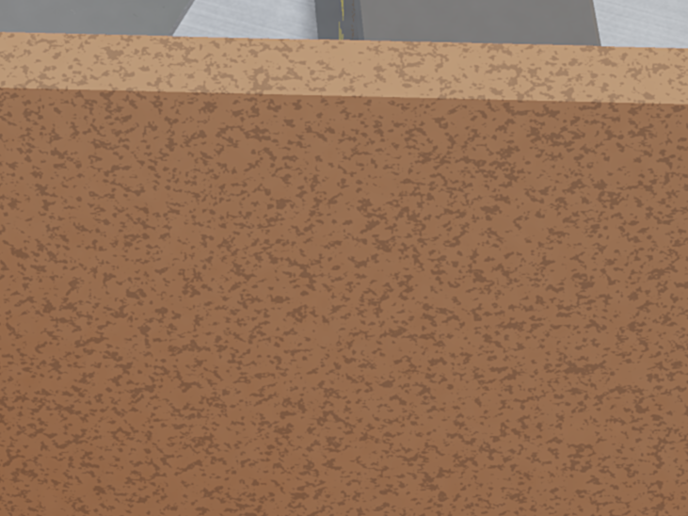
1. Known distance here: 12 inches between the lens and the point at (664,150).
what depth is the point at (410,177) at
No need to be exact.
12 inches
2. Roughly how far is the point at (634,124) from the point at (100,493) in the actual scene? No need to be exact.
3 inches
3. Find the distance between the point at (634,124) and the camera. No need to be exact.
12 inches
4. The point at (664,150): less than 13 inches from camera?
Yes
